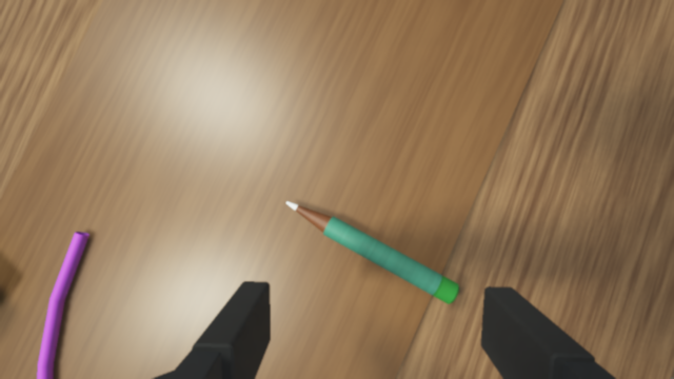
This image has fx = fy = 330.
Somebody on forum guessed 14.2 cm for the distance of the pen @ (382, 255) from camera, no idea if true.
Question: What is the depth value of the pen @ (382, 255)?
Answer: The camera is separated from the pen @ (382, 255) by 14.8 cm.

